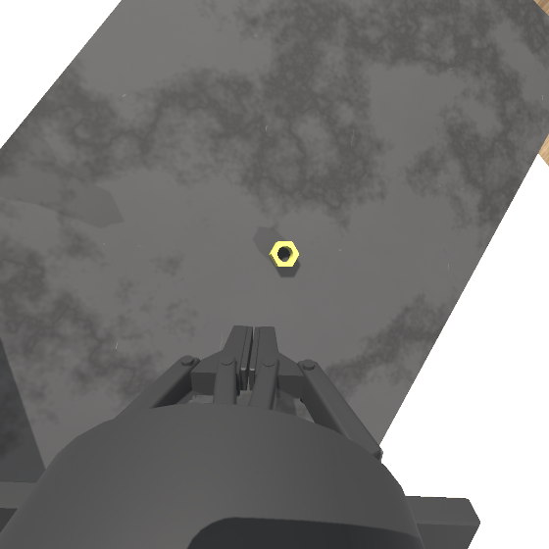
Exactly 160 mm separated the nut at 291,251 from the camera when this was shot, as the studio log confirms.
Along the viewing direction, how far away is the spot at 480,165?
about 190 mm
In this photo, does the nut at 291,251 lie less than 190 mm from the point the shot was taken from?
yep
